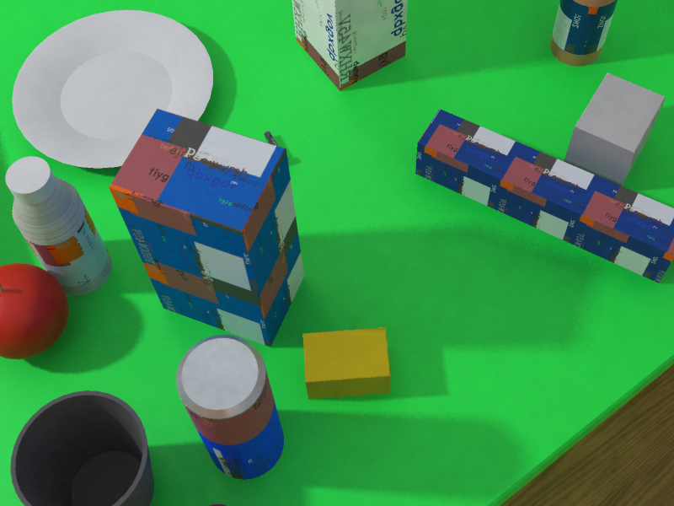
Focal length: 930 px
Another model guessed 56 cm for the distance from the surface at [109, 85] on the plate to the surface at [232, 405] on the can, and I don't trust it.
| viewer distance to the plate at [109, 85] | 82 cm |
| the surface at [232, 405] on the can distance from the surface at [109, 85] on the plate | 40 cm |
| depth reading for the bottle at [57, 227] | 64 cm |
